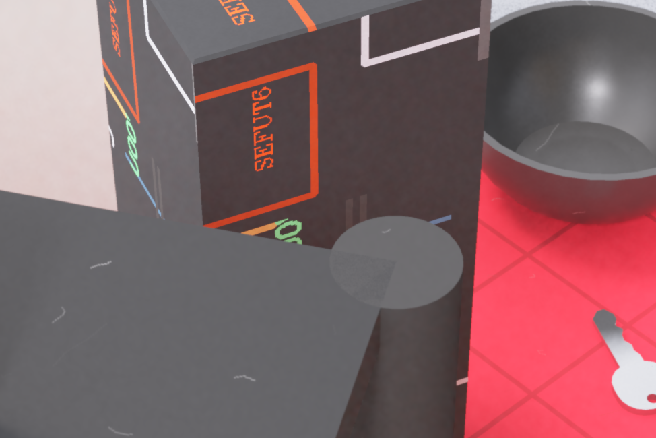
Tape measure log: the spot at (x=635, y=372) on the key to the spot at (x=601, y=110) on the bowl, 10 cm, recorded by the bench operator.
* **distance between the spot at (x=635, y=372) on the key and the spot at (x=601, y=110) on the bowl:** 10 cm.
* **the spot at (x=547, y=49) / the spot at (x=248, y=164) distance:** 22.9 cm.
